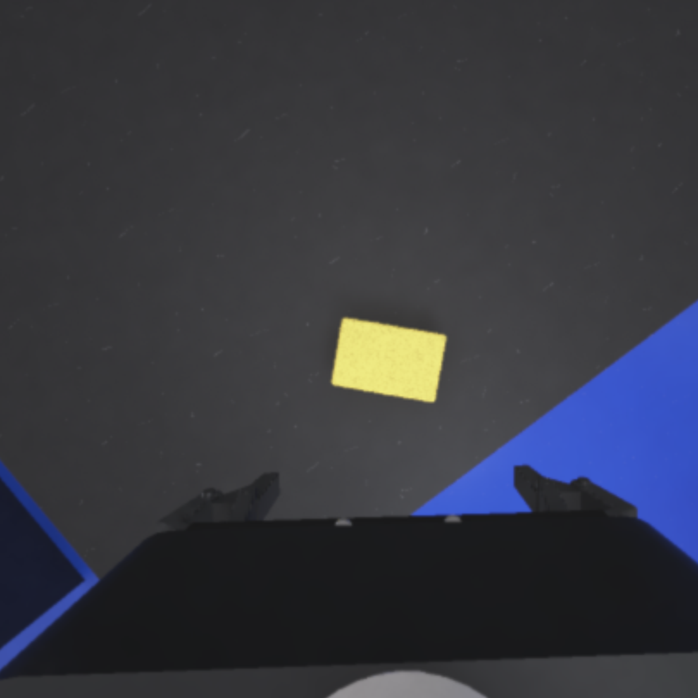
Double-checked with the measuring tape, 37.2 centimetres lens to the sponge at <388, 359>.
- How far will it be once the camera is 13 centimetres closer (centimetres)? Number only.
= 24.2
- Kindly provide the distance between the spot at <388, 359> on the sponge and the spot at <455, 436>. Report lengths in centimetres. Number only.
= 12.2
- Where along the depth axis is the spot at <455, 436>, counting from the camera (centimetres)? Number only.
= 39.2
